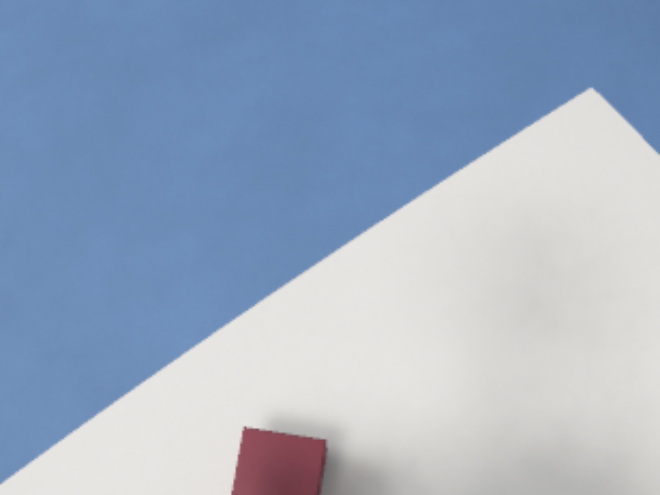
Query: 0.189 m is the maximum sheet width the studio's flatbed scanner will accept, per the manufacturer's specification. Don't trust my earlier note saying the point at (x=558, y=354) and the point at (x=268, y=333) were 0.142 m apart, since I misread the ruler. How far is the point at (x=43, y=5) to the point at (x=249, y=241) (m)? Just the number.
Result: 0.219
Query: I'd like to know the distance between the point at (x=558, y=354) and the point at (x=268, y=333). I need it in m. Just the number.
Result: 0.123
